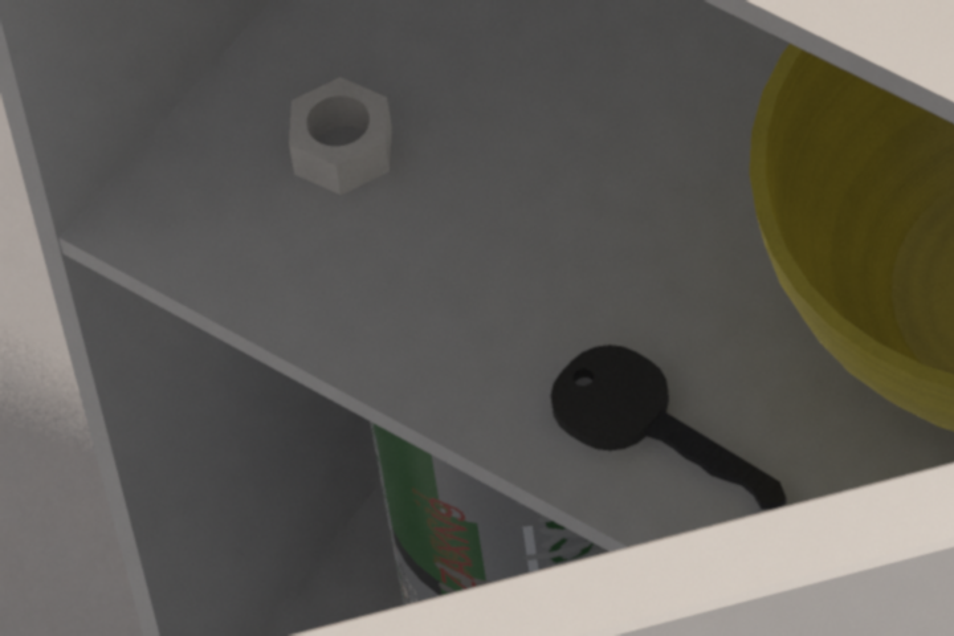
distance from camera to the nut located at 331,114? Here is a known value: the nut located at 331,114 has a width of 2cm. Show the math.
Physical span = 2.0 cm (as stated)
Endpoints: (290, 133), (390, 137)
Span in the image = √((390 − 290)² + (137 − 133)²) = 100 px
Focal length ≈ 5080 px
Distance = focal length × physical span / span in the image = 5080 × 2.0 / 100 = 101.6 cm
